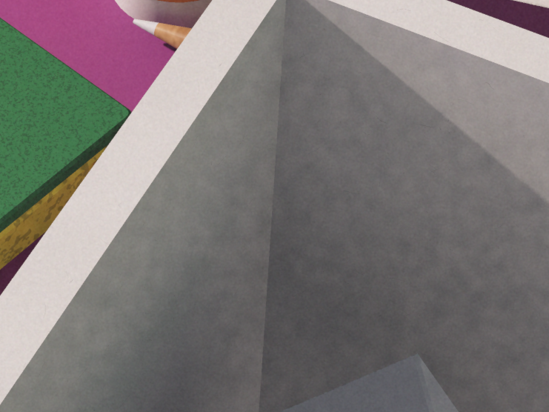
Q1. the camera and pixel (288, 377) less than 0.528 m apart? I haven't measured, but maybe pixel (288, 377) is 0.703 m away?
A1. yep

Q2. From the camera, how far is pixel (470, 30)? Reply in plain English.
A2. About 0.31 m.

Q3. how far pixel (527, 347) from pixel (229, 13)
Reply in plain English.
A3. It comes to 0.112 m.

